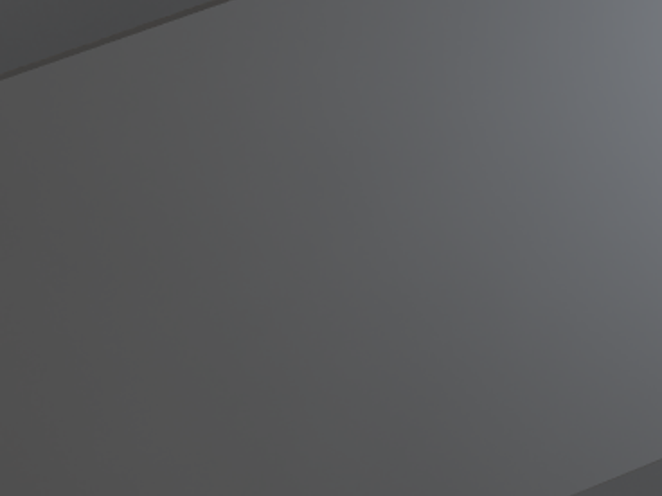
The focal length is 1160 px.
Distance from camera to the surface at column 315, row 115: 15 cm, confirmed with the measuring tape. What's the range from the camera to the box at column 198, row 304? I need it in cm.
15 cm
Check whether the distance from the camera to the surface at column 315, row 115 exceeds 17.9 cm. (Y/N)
N
